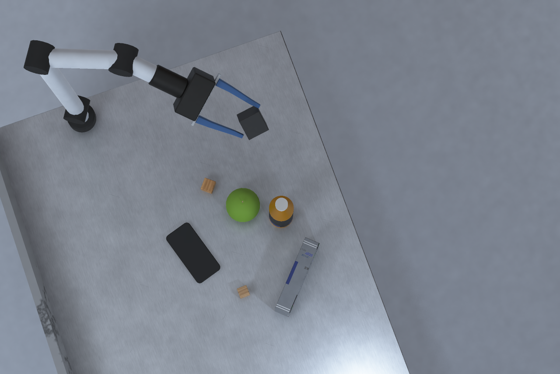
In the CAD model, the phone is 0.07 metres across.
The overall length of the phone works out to 0.15 metres.
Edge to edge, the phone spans 0.07 metres.
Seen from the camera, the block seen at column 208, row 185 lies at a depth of 3.2 metres.
